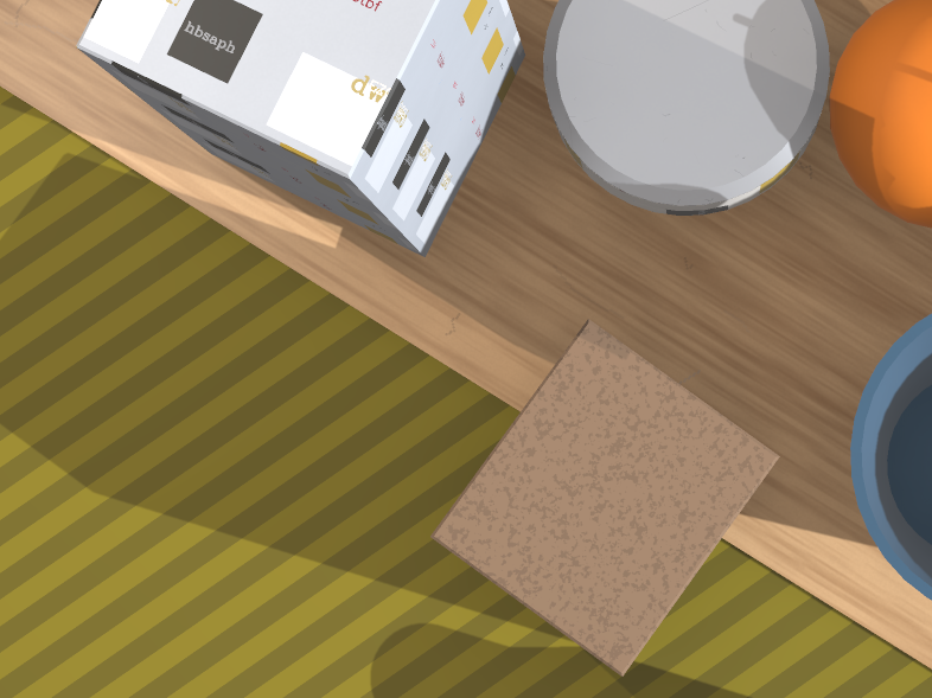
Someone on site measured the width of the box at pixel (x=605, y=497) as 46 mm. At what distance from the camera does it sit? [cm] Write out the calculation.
True span ≈ 4.6 cm, as given
Endpoints: (508, 427), (700, 565)
Apparent span = √((700 − 508)² + (565 − 427)²) = 236 px
Focal length ≈ 2770 px
Depth = focal length × true span ÷ apparent span = 2770 × 4.6 ÷ 236 = 54.0 cm
